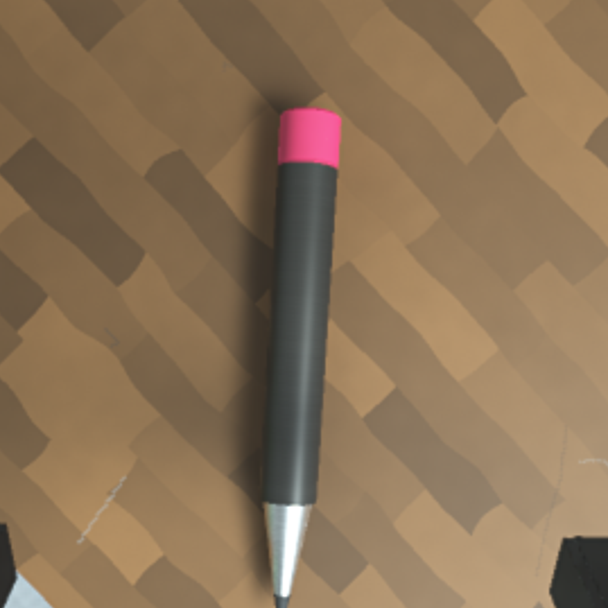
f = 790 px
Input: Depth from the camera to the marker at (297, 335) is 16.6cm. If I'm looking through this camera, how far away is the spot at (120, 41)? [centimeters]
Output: 18.3 cm
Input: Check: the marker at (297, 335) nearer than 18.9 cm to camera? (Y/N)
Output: Y
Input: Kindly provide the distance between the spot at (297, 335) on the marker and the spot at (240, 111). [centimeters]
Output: 5.3 cm
